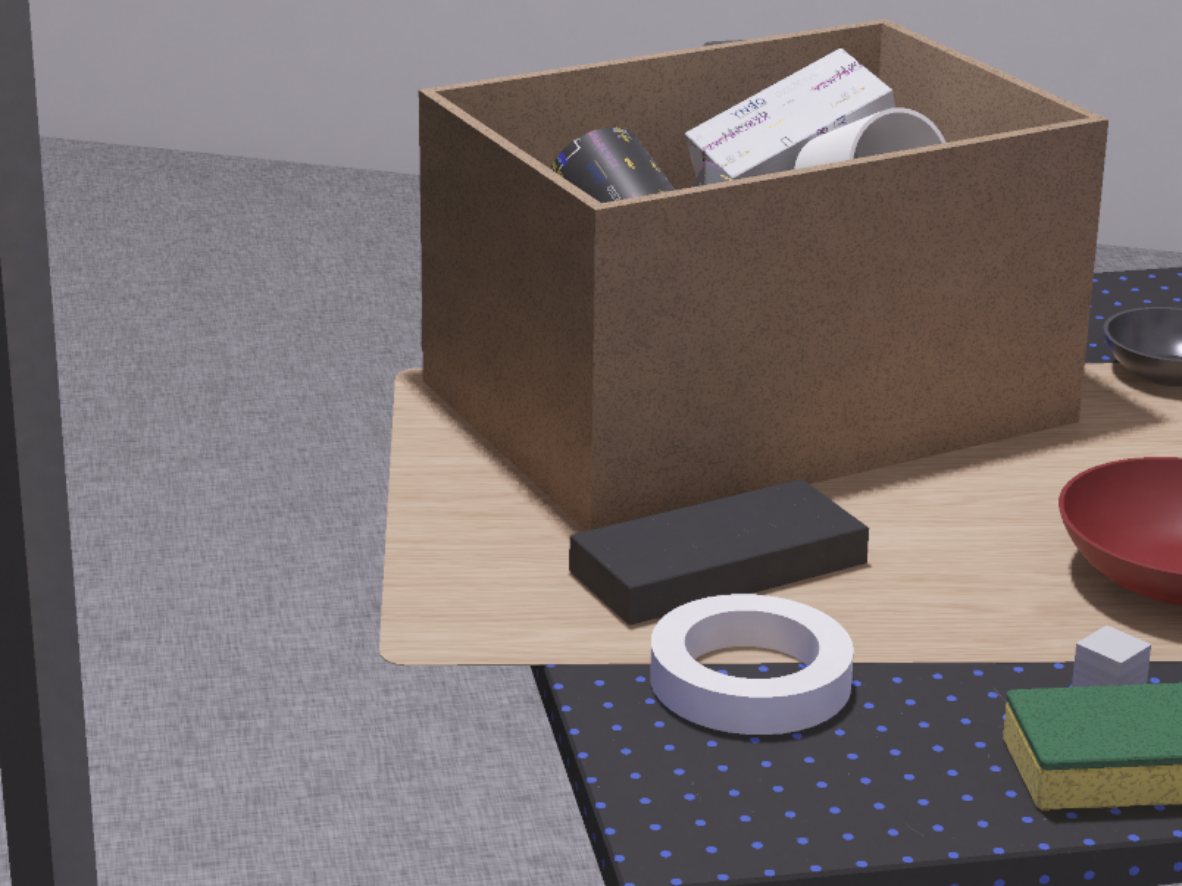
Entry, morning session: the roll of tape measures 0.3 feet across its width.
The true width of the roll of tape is 0.3 feet.
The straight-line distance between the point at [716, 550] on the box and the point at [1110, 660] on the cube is 0.7 feet.
